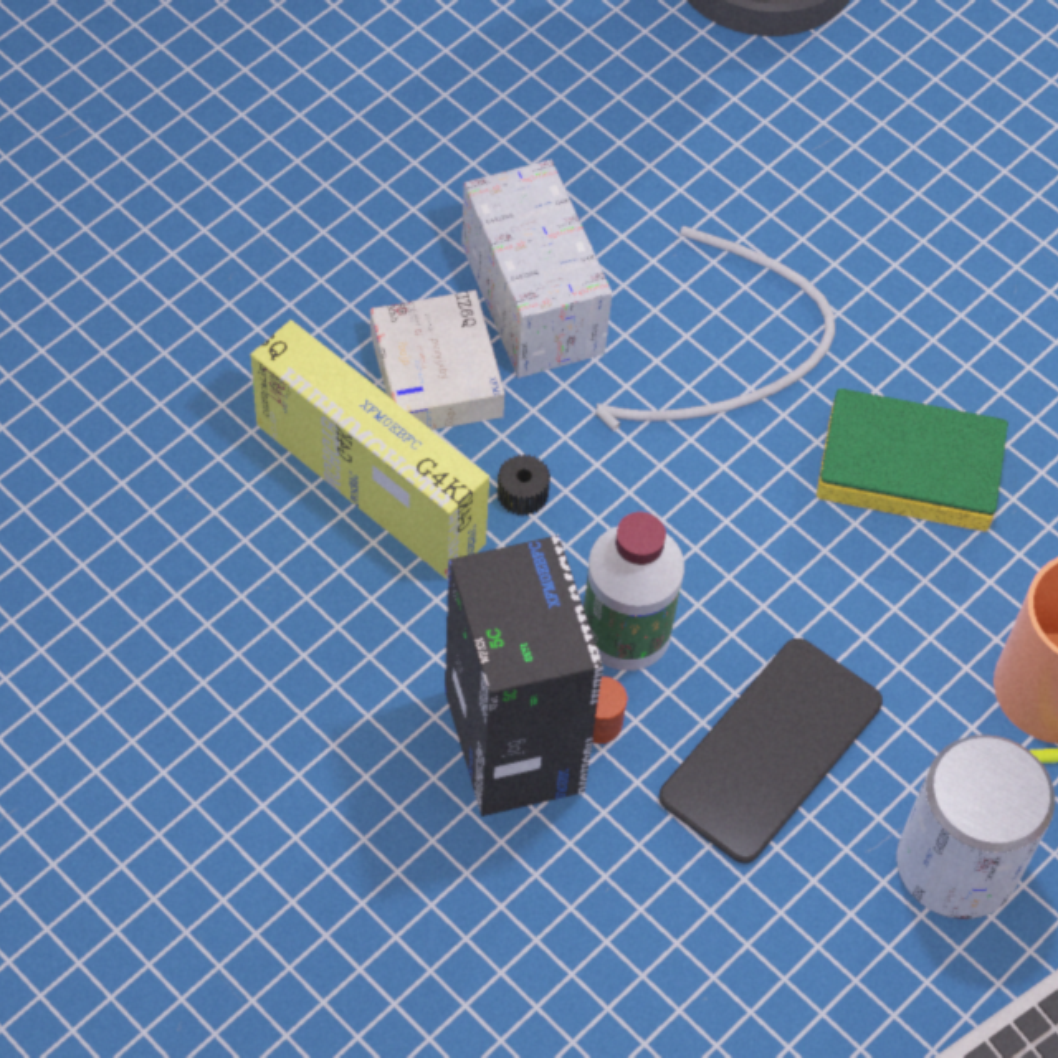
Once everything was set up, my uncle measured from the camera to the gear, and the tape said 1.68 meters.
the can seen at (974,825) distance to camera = 1.46 meters
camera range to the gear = 1.68 meters
